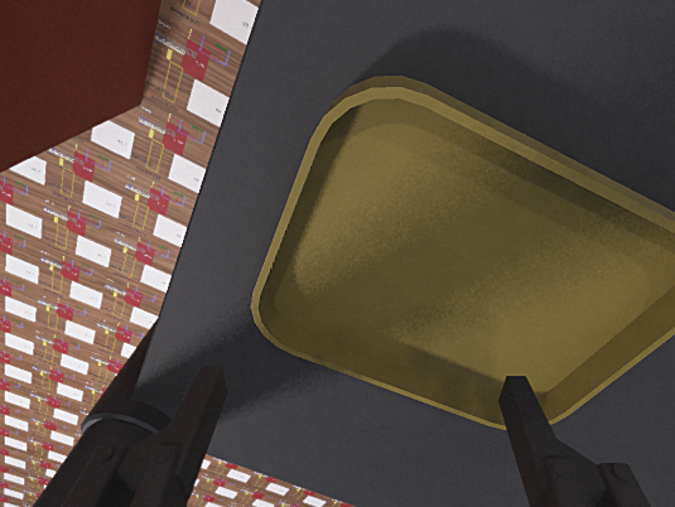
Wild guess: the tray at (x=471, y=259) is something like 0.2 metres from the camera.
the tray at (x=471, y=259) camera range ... 0.264 metres
